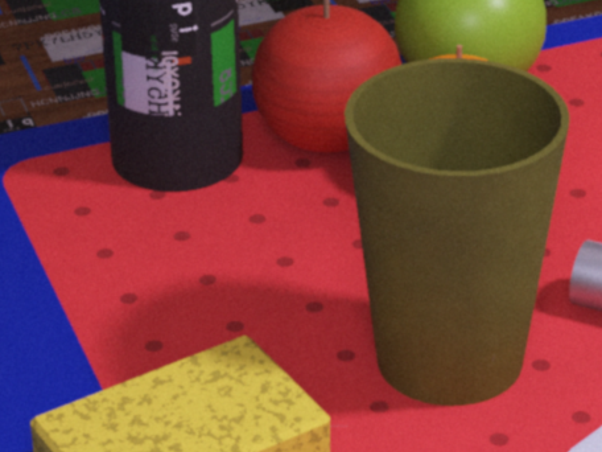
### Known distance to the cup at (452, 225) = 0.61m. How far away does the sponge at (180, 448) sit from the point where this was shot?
0.61m.

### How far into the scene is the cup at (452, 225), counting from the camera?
The camera is 0.61m from the cup at (452, 225).

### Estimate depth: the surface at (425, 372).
It's 0.65m away.

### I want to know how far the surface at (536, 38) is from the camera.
It's 0.787m away.

